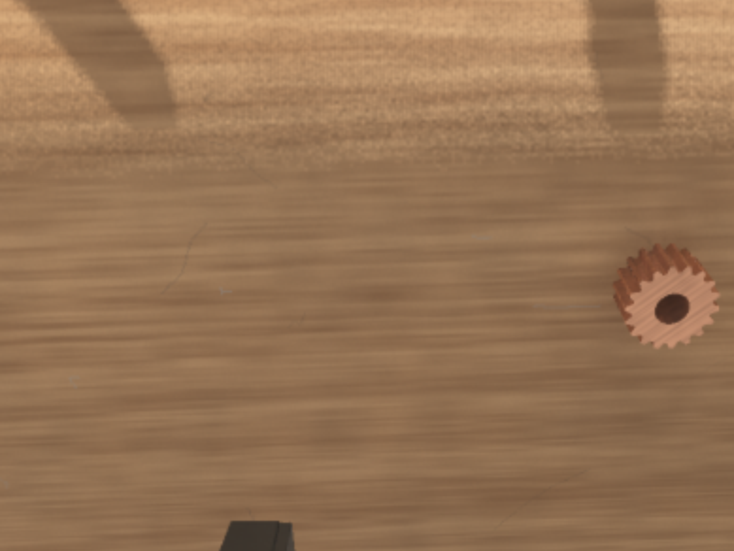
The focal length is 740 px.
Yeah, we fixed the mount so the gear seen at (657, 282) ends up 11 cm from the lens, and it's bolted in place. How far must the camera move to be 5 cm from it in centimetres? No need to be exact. Going by the figure you gave, it's 6 cm.
